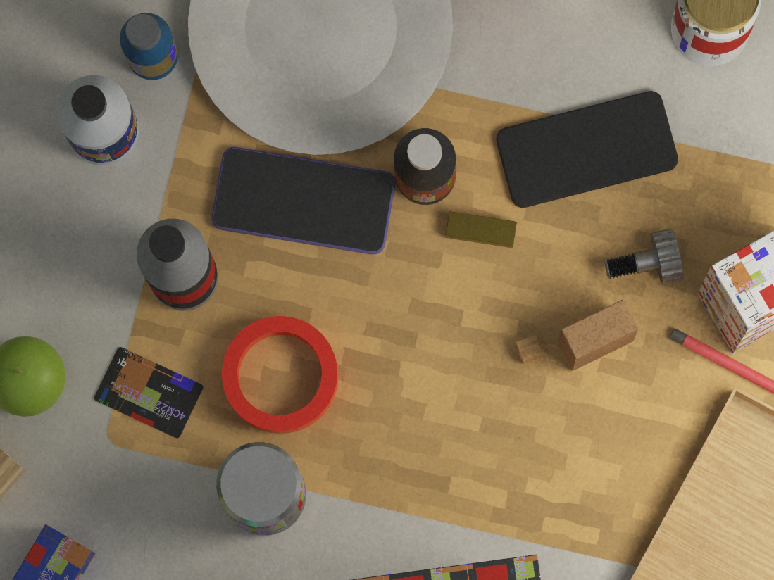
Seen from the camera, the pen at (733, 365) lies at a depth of 3.13 metres.
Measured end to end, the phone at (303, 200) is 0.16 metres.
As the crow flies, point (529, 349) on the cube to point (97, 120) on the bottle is 0.44 metres.
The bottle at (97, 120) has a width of 0.06 metres.
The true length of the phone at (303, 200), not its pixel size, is 0.16 metres.
